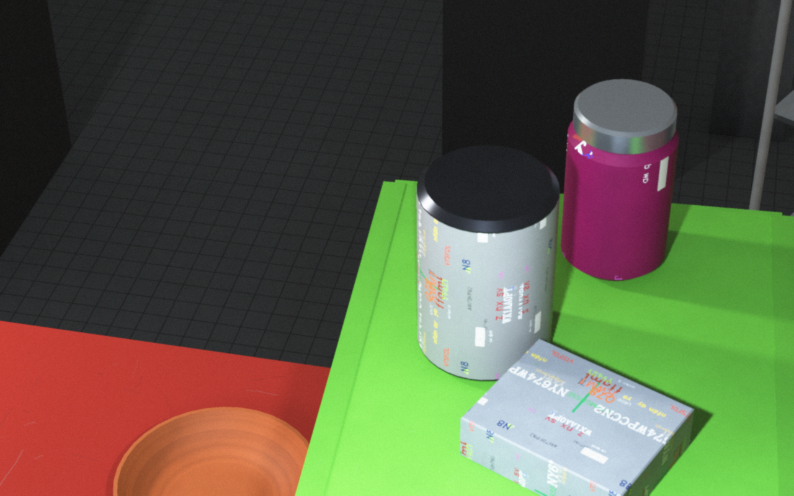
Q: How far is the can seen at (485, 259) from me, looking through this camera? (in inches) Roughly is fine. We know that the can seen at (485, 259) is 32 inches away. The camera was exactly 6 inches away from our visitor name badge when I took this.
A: 32 inches
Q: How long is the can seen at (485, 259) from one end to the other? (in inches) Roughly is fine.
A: approximately 5 inches
